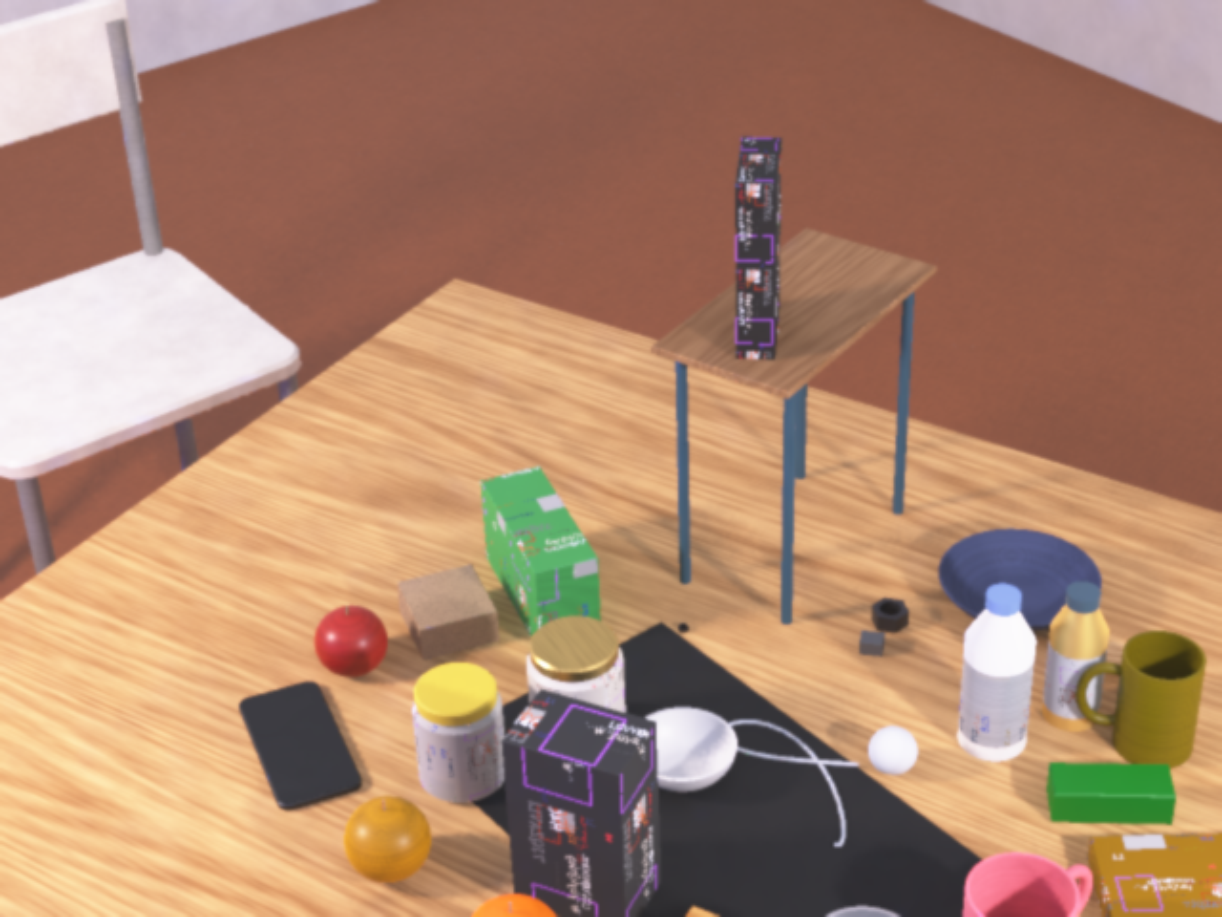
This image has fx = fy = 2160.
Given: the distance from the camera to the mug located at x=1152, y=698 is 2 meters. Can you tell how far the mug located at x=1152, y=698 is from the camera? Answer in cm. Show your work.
Distance = 200.0 cm (given)
There's nothing to calculate: the depth is 200.0 cm.
